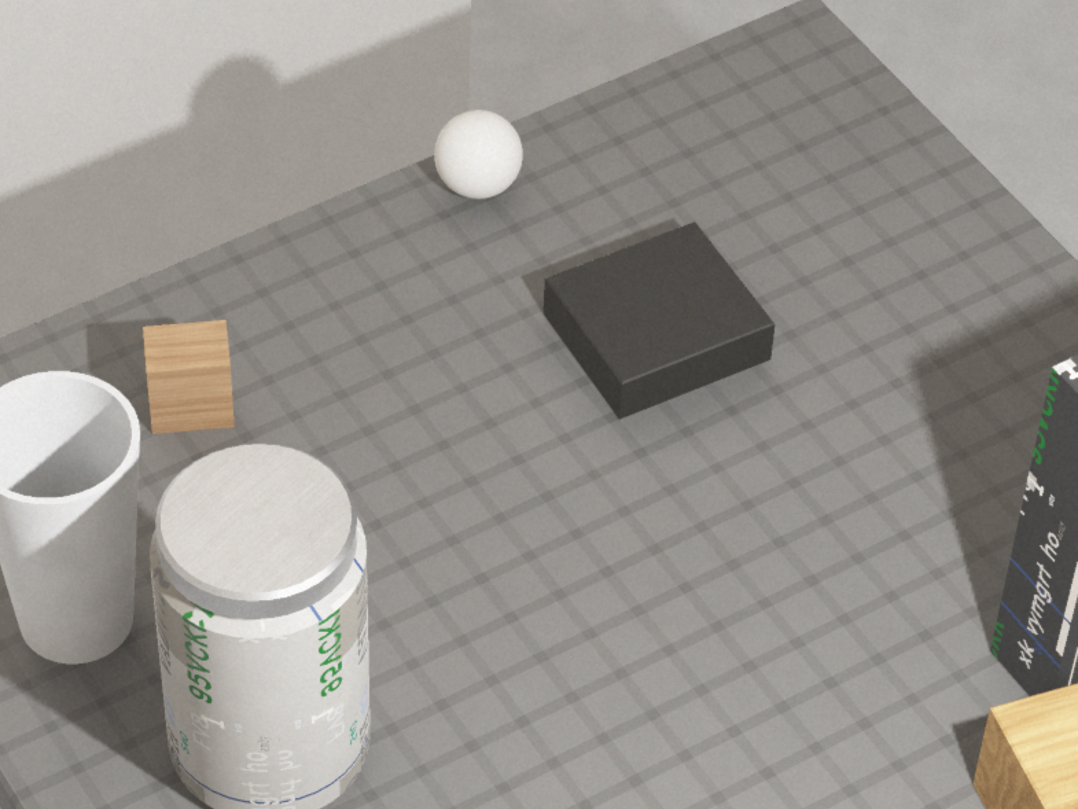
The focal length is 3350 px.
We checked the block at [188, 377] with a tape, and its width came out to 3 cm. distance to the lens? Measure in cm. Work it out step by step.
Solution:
Physical size ≈ 3.0 cm (your figure)
Opposite edges: (147, 380), (230, 373)
Apparent size = √((230 - 147)² + (380 - 373)²) = 83 px
Depth = focal length × physical size / apparent size = 3350 × 3.0 / 83 = 121.1 cm
